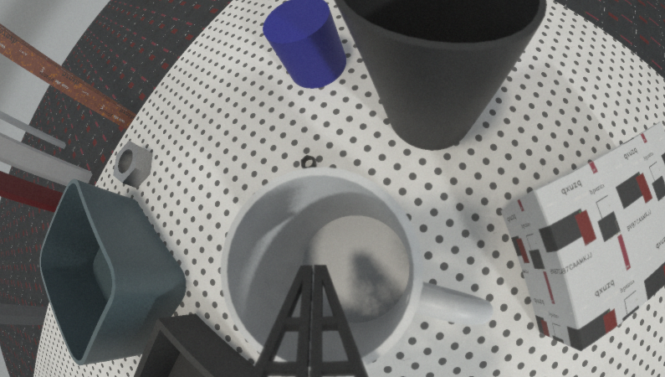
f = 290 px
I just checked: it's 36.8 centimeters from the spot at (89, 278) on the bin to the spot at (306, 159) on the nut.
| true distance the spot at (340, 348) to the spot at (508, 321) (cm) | 15.6 |
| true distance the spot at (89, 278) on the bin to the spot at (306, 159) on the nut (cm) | 36.8 |
